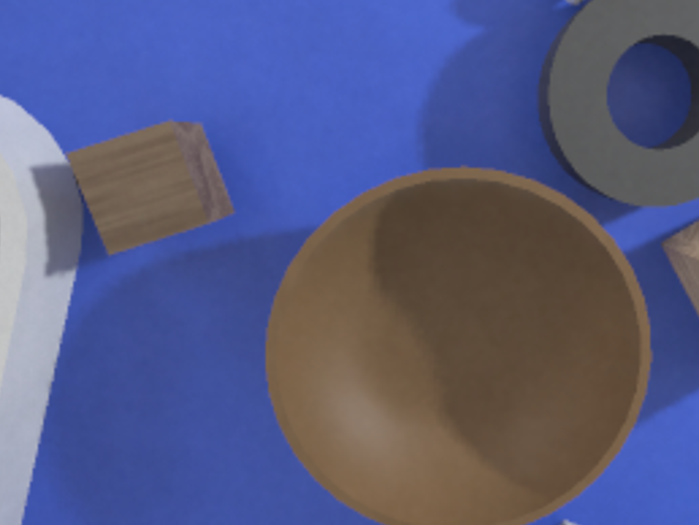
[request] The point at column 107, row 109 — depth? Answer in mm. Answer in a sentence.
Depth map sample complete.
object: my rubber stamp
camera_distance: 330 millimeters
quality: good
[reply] The point at column 107, row 109 is at a depth of 228 millimeters.
